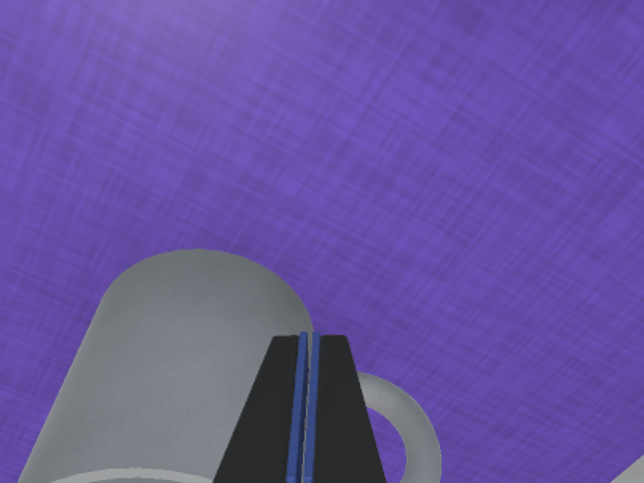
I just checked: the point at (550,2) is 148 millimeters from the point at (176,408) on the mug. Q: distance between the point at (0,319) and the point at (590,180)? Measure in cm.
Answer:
20.9 cm
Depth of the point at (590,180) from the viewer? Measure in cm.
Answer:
The camera is 21.9 cm from the point at (590,180).
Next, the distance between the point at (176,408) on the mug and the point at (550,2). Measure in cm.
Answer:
The answer is 14.8 cm.
